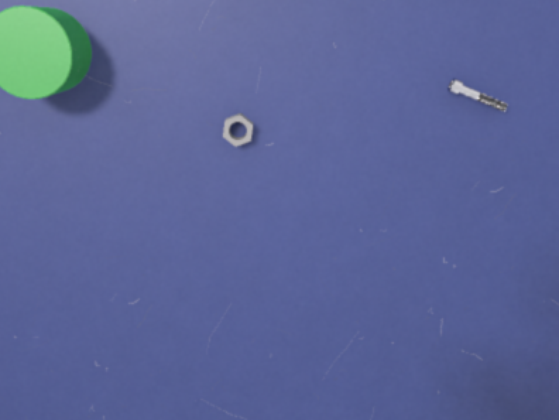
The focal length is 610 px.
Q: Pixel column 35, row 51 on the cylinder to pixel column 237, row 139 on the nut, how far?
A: About 14 cm apart.
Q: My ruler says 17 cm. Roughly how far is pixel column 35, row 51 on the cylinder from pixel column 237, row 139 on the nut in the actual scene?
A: 17 cm, as you mentioned.
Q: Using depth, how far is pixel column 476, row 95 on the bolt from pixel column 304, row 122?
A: 14.2 cm
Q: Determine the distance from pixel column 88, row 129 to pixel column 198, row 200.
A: It comes to 11.2 cm.
